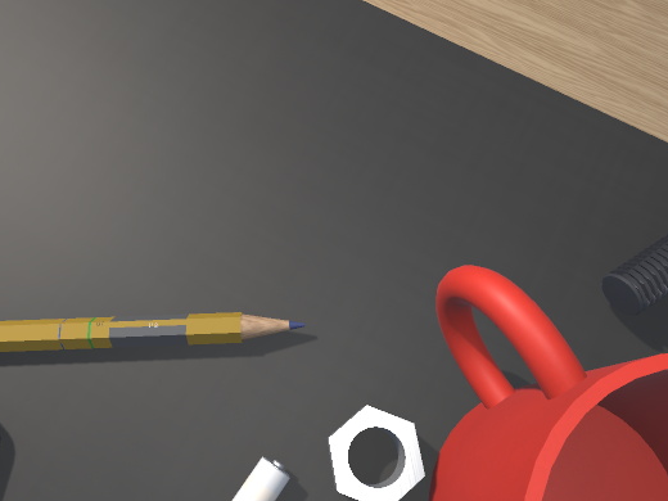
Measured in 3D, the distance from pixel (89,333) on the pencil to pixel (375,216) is 10.3 cm.
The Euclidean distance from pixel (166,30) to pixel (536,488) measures 20.5 cm.
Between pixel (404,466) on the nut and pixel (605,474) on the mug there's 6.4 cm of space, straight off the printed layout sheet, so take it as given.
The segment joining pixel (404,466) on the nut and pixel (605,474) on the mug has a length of 6.4 cm.
